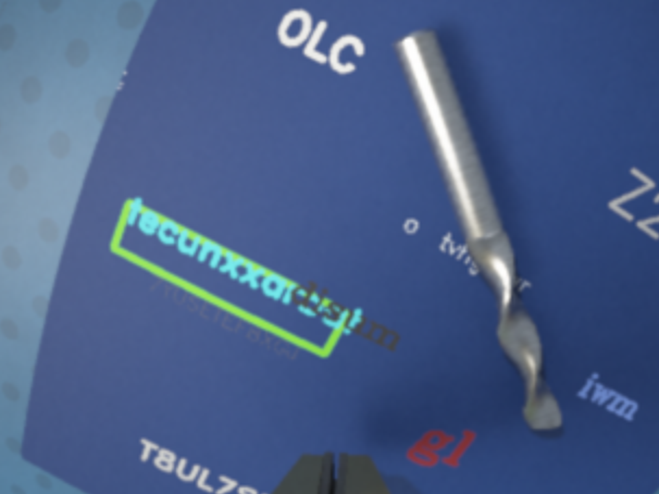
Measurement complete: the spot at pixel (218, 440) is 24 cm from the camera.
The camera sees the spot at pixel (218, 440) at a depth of 24 cm.
